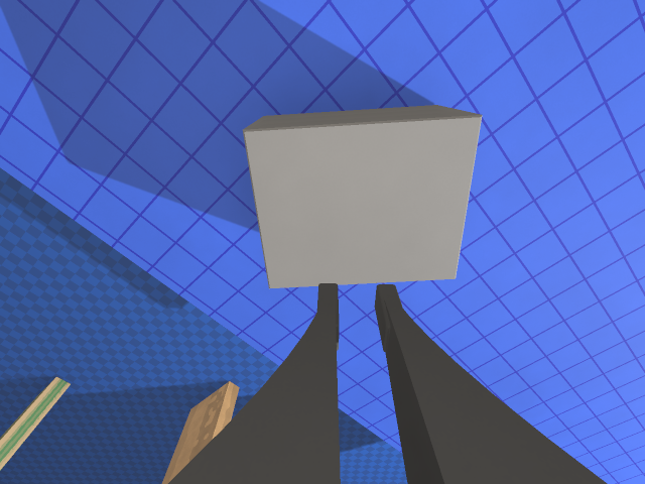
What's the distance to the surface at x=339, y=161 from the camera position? Approx. 140 mm
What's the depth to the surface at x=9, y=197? Approx. 1001 mm
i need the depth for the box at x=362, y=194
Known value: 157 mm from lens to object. 157 mm
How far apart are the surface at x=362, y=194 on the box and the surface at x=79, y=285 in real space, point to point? Approx. 1469 mm
